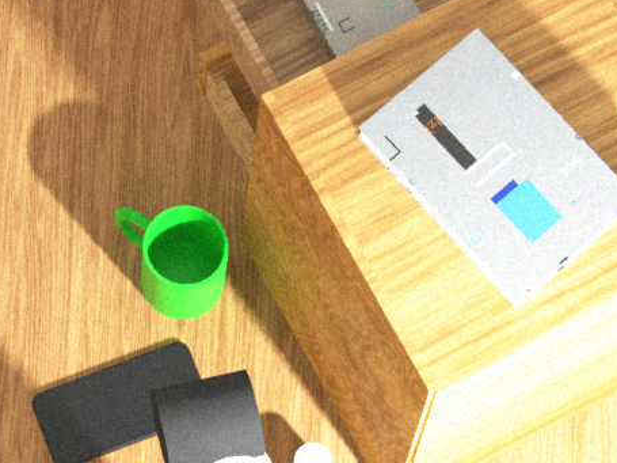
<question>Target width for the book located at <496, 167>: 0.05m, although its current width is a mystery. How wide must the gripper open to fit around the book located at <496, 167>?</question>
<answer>0.13m.</answer>
